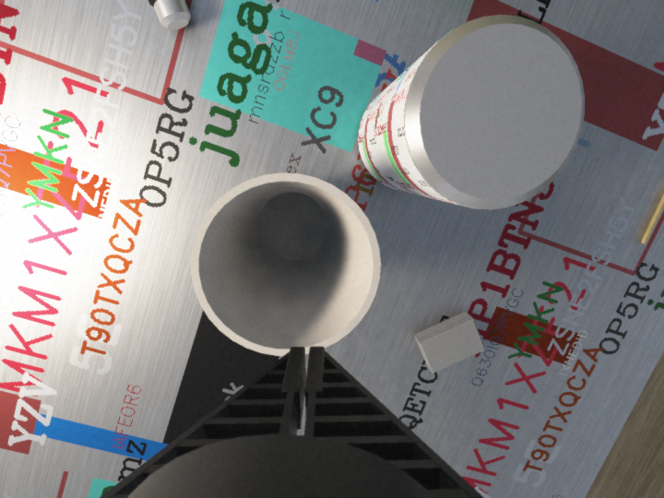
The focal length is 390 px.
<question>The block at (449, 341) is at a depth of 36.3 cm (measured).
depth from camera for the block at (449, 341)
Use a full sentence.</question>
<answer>Seen from the camera, the block at (449, 341) lies at a depth of 36.3 cm.</answer>
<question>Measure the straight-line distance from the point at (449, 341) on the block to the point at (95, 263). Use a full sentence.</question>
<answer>The Euclidean distance from the point at (449, 341) on the block to the point at (95, 263) measures 32.4 cm.</answer>
